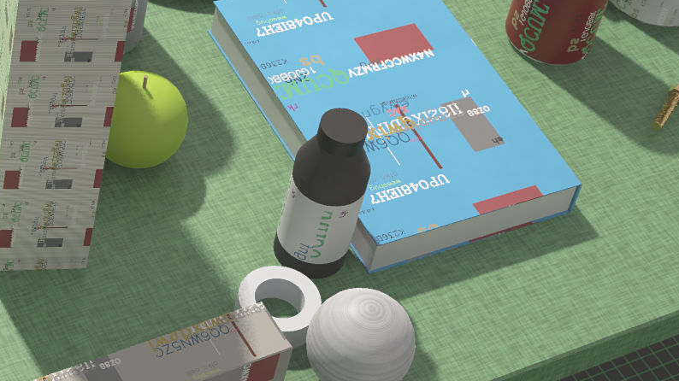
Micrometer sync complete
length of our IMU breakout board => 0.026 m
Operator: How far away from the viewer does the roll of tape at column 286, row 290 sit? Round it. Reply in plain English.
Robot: The camera sees the roll of tape at column 286, row 290 at a depth of 1.4 m.
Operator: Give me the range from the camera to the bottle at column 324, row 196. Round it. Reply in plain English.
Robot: Measured from the camera, the bottle at column 324, row 196 is 1.3 m away.
